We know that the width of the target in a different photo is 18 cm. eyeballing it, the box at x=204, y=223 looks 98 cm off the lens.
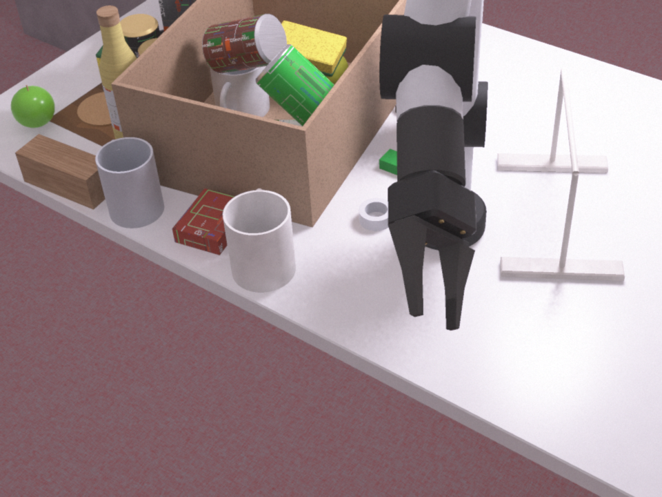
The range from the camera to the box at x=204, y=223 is 145 cm.
